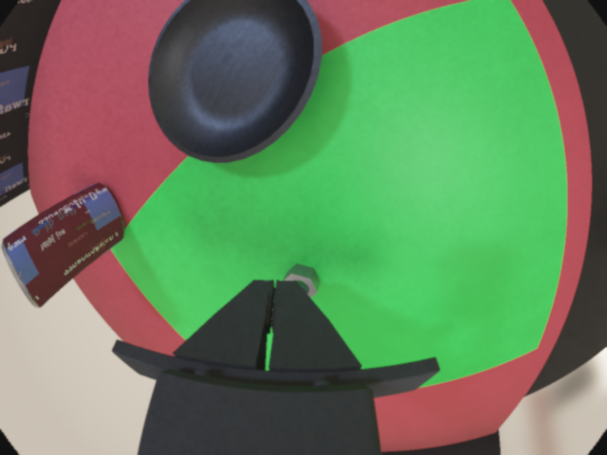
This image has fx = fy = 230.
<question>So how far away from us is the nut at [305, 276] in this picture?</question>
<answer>4.9 inches</answer>
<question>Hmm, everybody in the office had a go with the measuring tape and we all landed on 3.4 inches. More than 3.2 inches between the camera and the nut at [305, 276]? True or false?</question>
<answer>true</answer>
